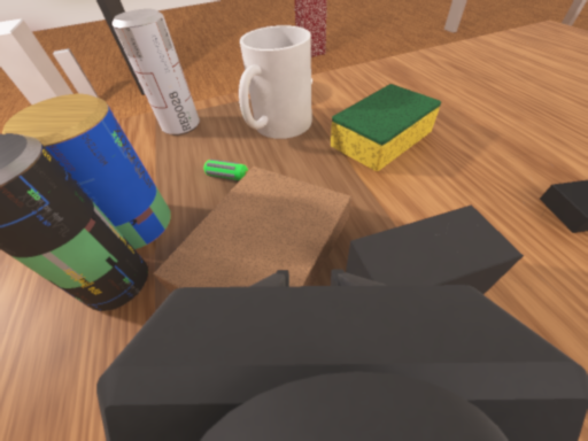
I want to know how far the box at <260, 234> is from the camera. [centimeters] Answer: Approximately 22.9 centimetres.
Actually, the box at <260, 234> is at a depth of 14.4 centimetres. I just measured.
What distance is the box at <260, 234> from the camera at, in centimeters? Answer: 14.4 centimetres, going by the figure you gave.
